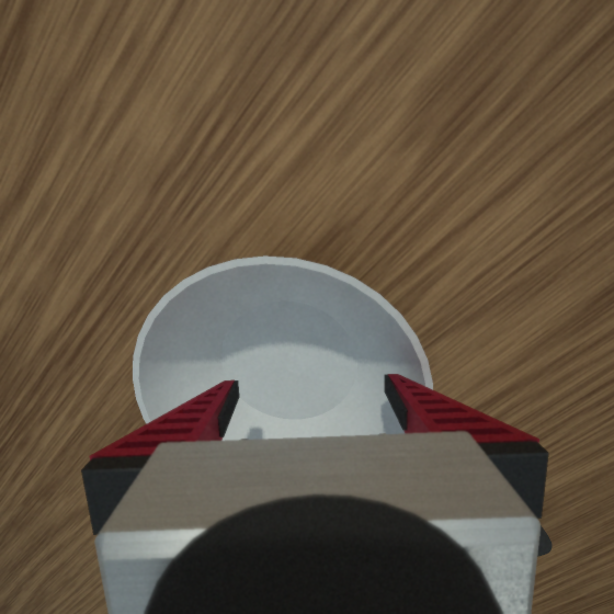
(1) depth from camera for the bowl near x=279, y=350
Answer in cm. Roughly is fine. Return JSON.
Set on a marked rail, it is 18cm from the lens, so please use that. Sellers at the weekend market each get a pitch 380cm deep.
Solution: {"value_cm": 18}
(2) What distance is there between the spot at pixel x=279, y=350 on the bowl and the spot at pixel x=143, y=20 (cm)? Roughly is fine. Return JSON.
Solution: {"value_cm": 14}
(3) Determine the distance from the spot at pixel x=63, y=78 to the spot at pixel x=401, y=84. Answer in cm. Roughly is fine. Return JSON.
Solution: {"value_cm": 13}
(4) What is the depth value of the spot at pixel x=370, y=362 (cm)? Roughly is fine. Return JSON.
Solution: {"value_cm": 17}
